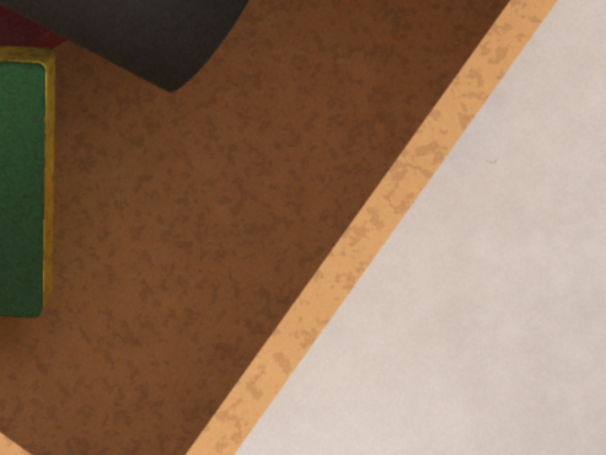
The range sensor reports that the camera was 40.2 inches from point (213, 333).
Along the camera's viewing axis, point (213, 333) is 40.2 inches out.
